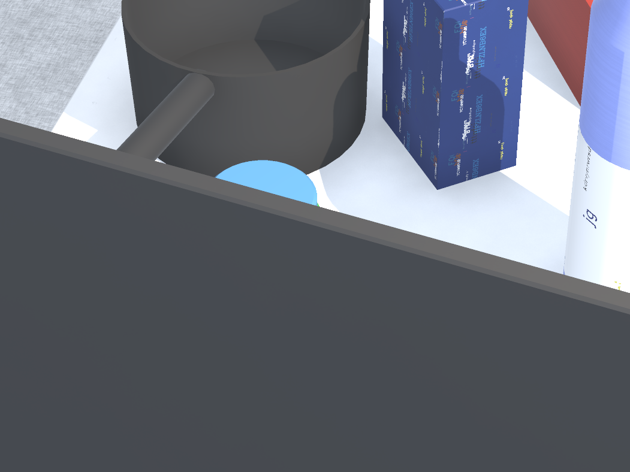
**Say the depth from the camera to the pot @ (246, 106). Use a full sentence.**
The pot @ (246, 106) sits 120.8 cm from the camera.

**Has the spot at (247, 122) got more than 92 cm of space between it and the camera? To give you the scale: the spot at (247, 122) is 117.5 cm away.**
Yes.

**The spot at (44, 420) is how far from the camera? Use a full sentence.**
The camera sees the spot at (44, 420) at a depth of 62.2 cm.

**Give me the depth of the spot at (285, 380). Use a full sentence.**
The distance from the camera to the spot at (285, 380) is 55.5 cm.

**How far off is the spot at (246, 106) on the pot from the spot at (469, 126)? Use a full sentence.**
The spot at (246, 106) on the pot and the spot at (469, 126) are 14.4 cm apart.

